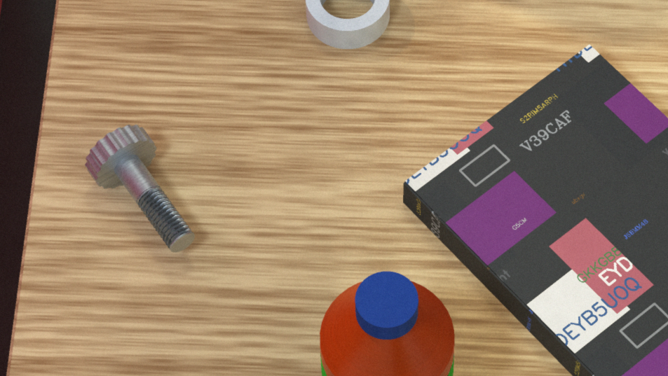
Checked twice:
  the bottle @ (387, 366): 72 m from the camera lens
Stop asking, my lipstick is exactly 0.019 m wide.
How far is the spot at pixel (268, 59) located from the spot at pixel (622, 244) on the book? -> Estimated: 0.23 m.
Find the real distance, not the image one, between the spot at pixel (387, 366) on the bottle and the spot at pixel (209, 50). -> Estimated: 0.29 m.
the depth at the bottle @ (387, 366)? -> 72 m can't be right. It looks like about 1.13 m.
